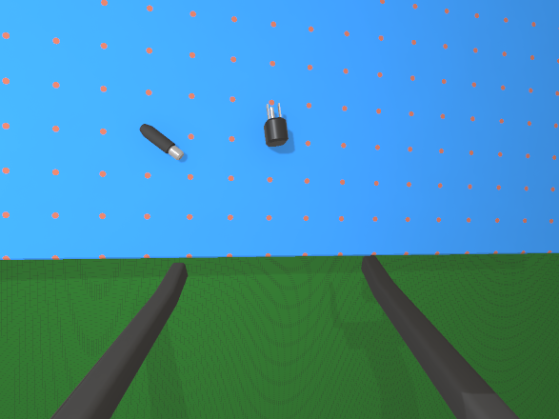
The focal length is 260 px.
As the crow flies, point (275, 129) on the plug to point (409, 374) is 58.4 in.
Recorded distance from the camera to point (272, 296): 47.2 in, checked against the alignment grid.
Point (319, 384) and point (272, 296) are 19.1 in apart.
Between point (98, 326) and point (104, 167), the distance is 43.3 in.
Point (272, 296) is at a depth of 47.2 in.
